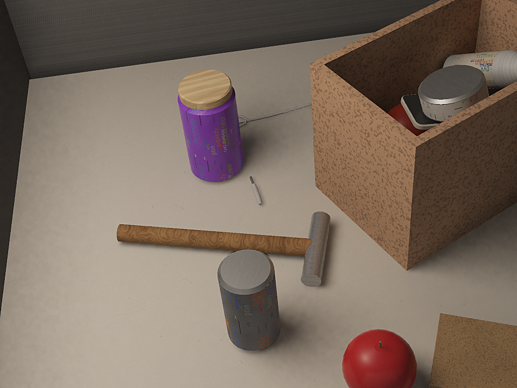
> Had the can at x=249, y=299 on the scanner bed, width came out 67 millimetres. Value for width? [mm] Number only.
67
